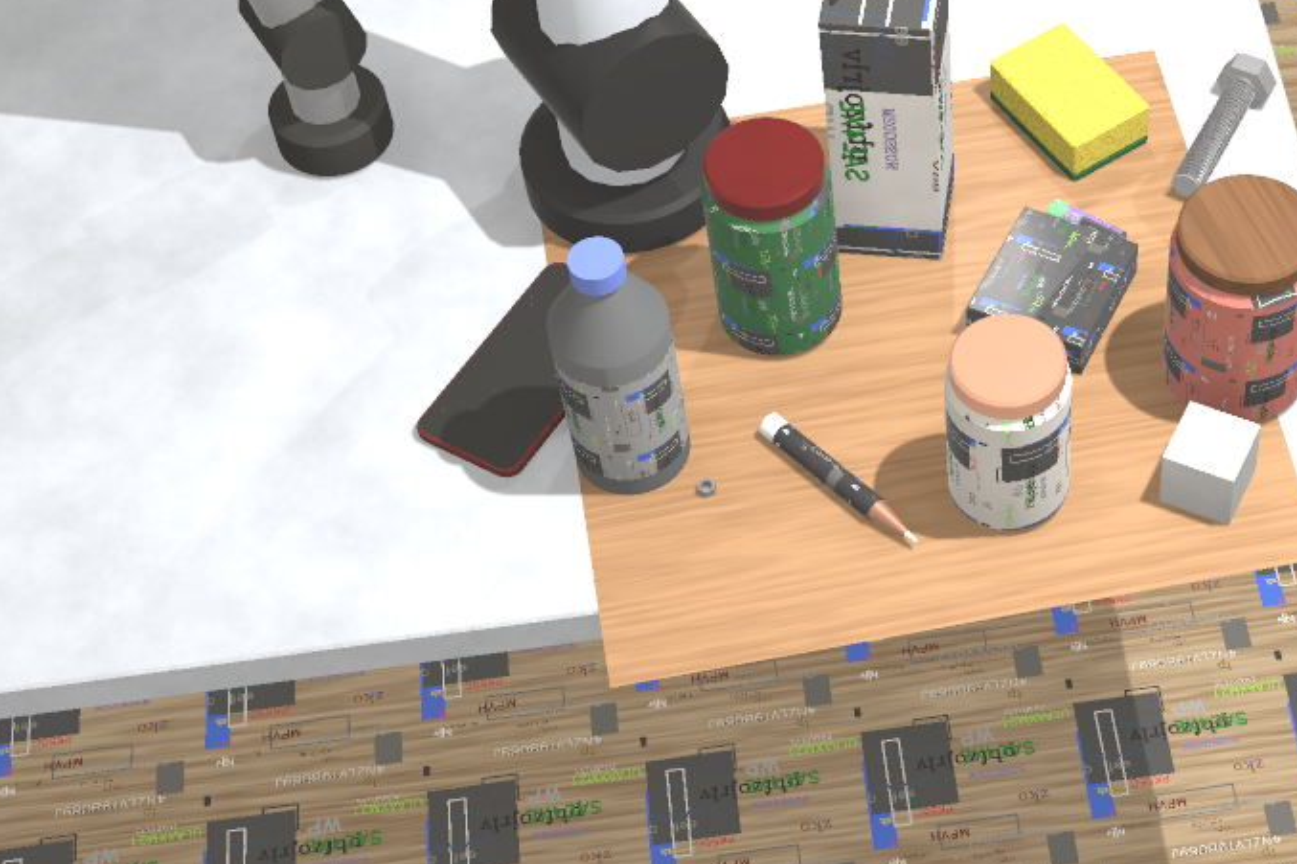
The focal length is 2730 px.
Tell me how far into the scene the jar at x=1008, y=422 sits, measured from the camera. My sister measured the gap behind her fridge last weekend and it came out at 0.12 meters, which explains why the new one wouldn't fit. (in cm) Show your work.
Physical size ≈ 6.6 cm
Opposite edges: (947, 422), (1069, 422)
Size in the image = 1069 - 947 = 122 px
Depth = focal length · physical size / size in the image = 2730 · 6.6 / 122 = 147.7 cm
